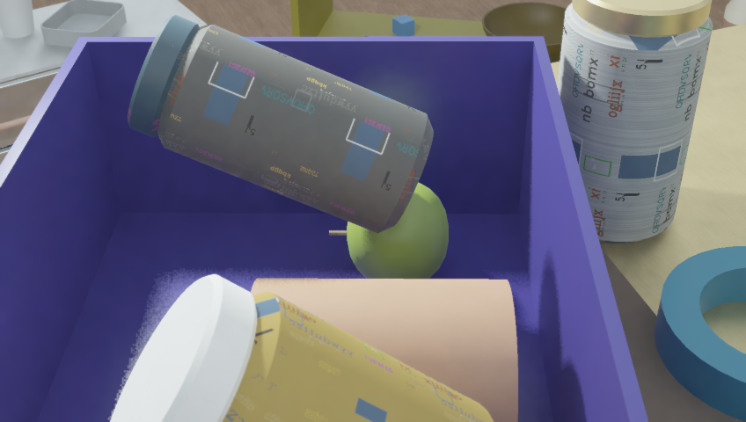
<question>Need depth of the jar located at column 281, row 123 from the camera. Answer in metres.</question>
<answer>0.453</answer>
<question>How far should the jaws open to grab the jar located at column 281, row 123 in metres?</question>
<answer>0.063</answer>
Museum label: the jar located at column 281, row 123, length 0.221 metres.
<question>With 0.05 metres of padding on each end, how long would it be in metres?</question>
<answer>0.321</answer>
